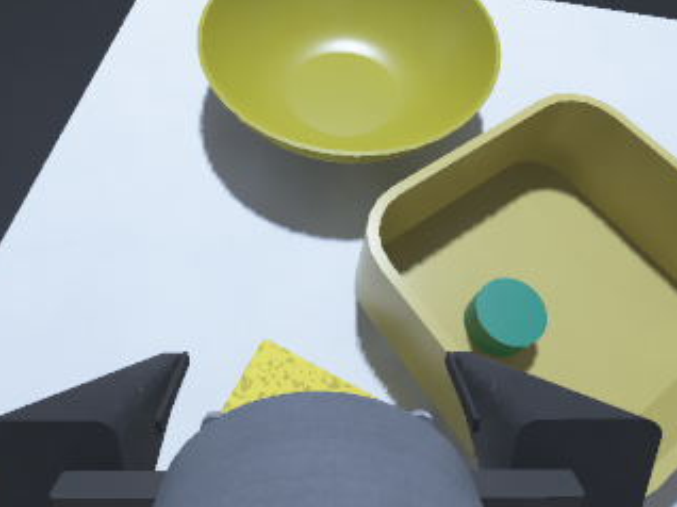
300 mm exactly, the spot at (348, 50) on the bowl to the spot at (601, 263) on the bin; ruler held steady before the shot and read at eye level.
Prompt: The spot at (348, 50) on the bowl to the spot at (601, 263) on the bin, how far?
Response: The spot at (348, 50) on the bowl and the spot at (601, 263) on the bin are 300 mm apart.

